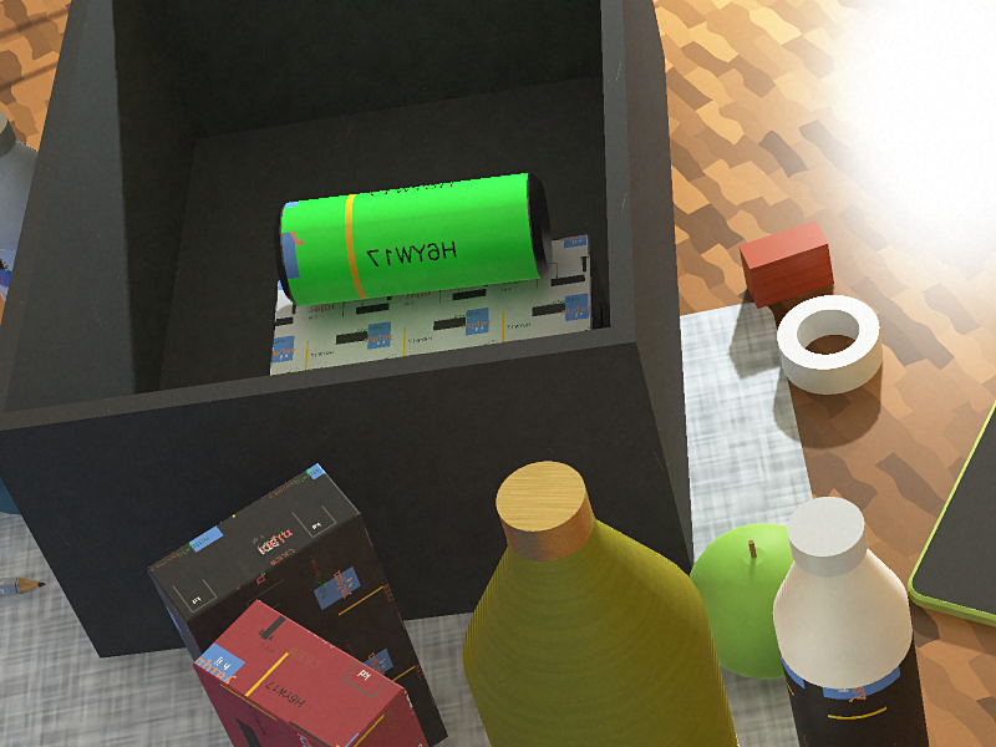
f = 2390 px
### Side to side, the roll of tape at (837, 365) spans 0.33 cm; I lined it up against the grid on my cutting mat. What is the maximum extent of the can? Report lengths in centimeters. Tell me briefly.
I'd say 14 cm.

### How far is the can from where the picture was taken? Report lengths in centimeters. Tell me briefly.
I'd say 118 cm.

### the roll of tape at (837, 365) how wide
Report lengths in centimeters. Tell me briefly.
0.33 cm can't be right. It looks like about 5 cm.

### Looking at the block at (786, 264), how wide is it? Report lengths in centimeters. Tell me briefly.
Something like 5 cm.

